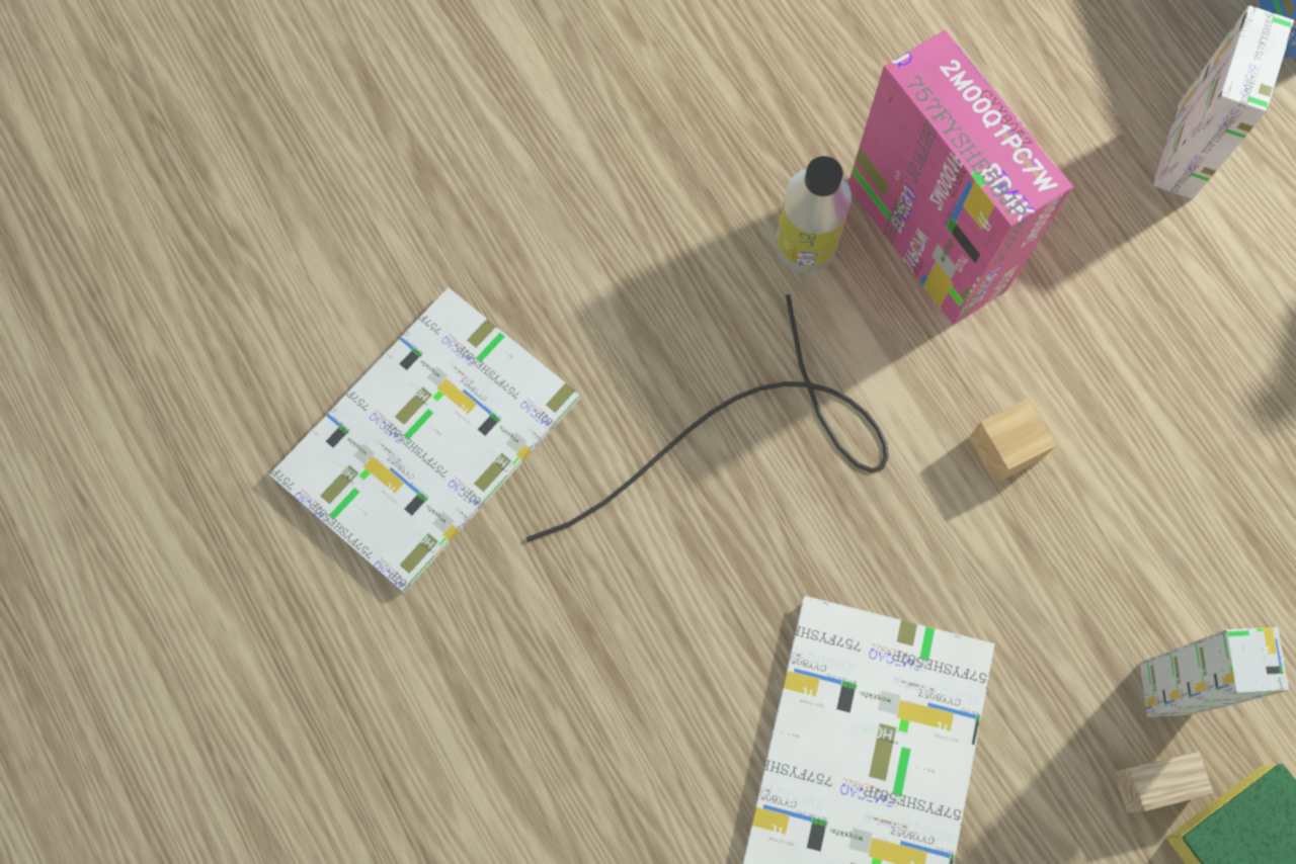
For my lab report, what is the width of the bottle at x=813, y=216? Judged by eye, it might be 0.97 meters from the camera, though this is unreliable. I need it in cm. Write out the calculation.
Depth ~ 116.9 cm
Edge pixels: (783, 206), (845, 222)
Apparent size = sqrt((845 - 783)**2 + (222 - 206)**2) = 64 px
Focal length ~ 1410 px
Physical size = depth * apparent size / focal length = 116.9 * 64 / 1410 = 5.3 cm
